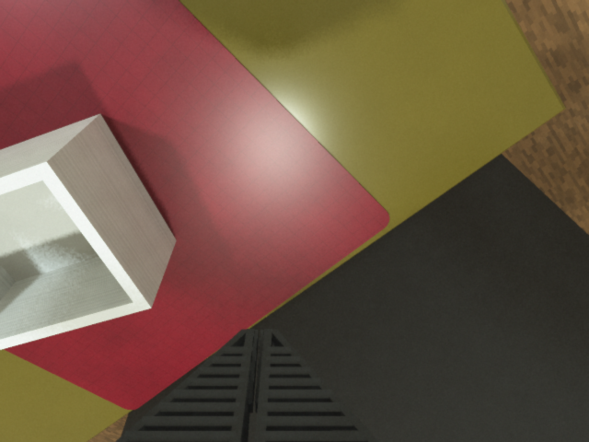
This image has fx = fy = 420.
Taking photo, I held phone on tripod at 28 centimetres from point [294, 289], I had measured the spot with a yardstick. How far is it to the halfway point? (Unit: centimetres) 14 centimetres
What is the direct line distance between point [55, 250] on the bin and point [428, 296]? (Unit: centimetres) 48 centimetres
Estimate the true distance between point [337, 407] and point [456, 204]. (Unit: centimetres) 63 centimetres
